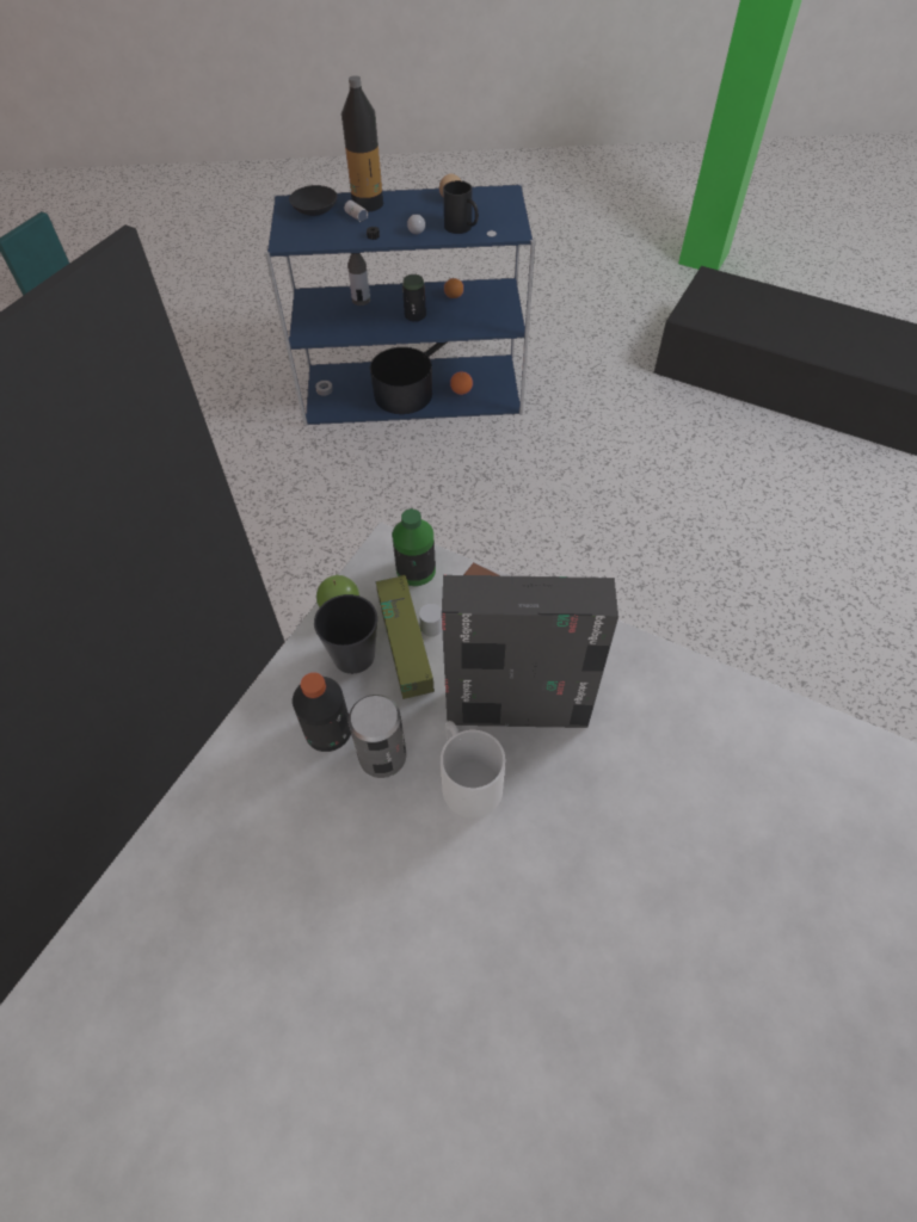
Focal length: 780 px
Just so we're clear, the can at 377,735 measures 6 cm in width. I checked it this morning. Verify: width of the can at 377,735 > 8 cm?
No
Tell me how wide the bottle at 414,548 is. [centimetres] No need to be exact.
6
